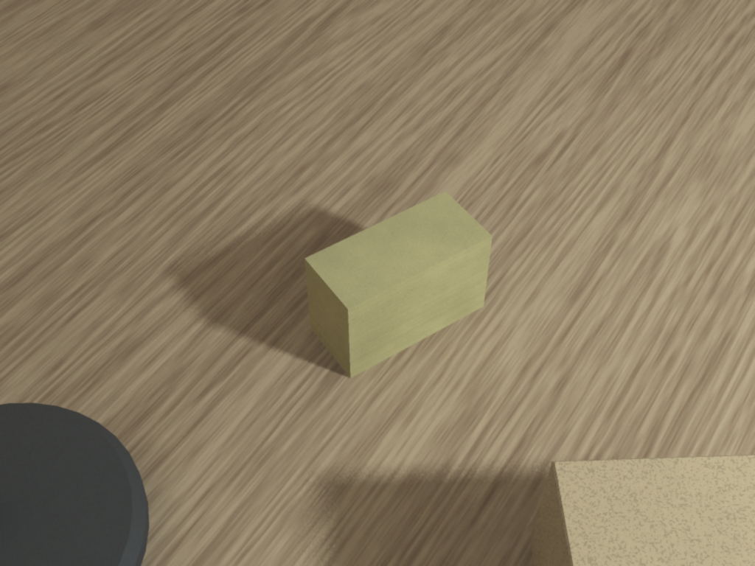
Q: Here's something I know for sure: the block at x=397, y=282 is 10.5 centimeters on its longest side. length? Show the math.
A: Actual span = 10.5 cm (from the question)
There's nothing to calculate: the length is 10.5 cm.
